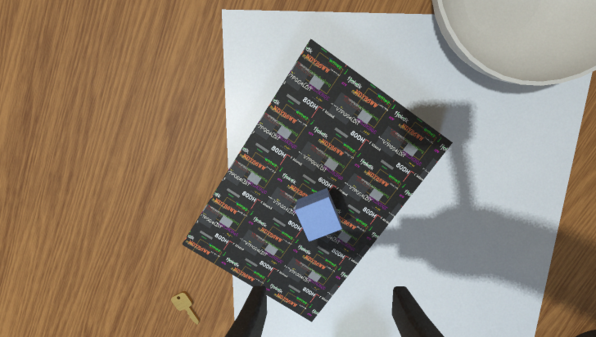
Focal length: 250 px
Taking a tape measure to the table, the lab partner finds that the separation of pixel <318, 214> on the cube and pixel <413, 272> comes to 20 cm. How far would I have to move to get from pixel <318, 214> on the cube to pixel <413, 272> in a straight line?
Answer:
20 cm.
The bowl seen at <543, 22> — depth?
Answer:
28.3 cm.
